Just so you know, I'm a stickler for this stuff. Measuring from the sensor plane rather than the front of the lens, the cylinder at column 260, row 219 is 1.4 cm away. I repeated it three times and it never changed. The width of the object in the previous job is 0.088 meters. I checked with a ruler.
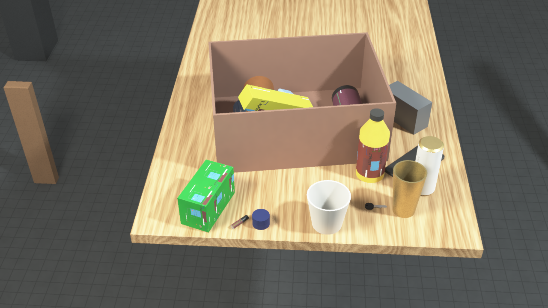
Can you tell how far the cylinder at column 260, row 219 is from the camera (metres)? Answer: About 1.4 meters, going by the photo. Is 1.4 cm a typo?
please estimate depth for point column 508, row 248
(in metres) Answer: Approximately 2.6 meters
